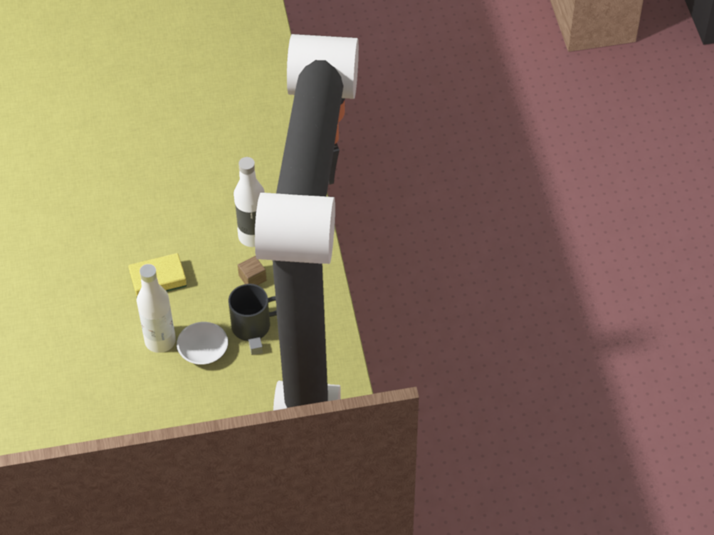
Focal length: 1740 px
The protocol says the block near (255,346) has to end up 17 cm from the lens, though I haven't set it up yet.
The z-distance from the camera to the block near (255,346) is 334 cm.
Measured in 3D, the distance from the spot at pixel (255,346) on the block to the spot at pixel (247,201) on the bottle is 29 cm.
